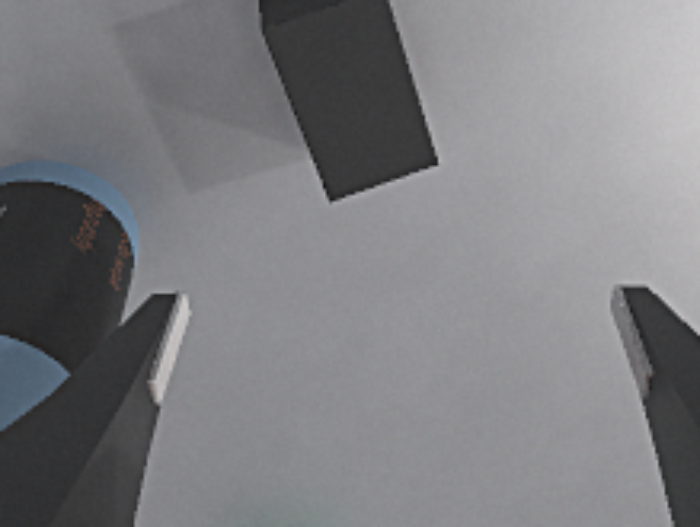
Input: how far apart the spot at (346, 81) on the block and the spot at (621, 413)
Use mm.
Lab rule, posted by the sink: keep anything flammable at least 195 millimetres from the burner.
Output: Close to 231 millimetres.
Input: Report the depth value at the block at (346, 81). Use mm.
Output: 221 millimetres, roughly.
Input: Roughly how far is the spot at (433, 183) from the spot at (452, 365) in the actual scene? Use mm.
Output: 90 millimetres
